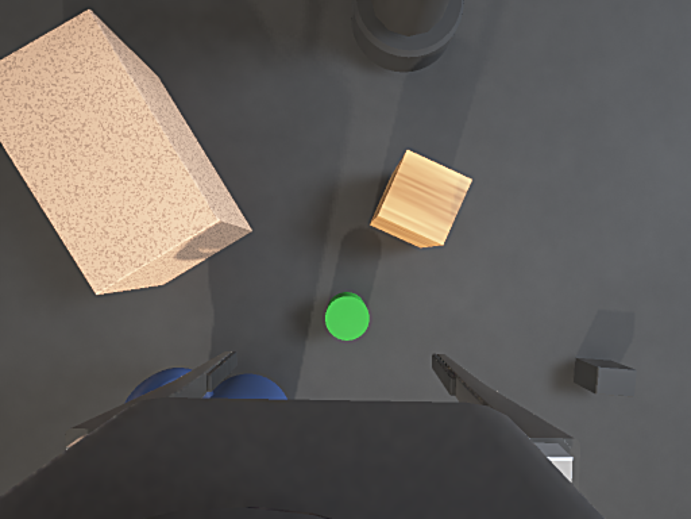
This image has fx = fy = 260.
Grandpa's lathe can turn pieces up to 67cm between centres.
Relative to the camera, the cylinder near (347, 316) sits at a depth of 20cm.
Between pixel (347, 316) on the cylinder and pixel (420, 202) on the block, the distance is 10cm.
